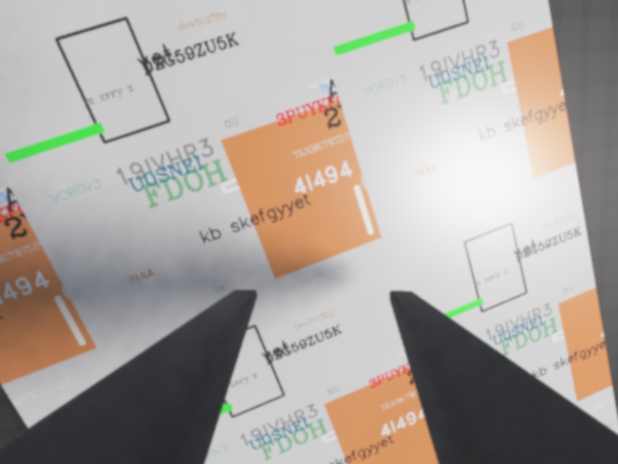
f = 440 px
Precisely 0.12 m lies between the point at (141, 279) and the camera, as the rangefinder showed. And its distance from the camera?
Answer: 0.12 m
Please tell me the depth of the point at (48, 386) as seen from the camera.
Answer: 0.121 m
